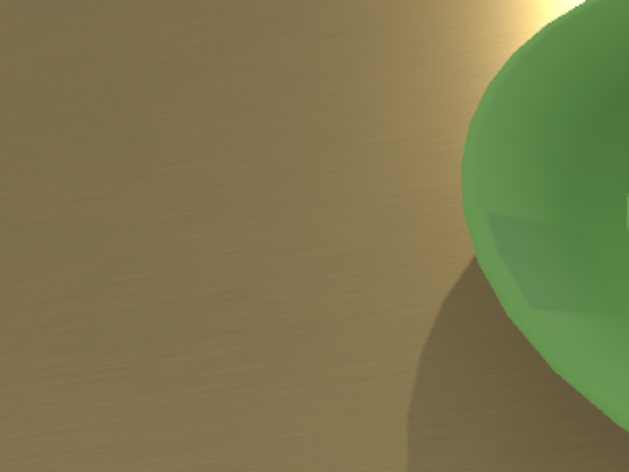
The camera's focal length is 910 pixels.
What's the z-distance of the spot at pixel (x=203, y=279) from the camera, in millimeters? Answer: 214 mm
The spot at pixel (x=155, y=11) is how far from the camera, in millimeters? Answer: 300 mm
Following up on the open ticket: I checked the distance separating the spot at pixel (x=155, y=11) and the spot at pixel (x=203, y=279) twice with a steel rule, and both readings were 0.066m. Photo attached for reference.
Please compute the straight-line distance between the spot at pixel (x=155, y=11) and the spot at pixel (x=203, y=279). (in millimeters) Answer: 66 mm
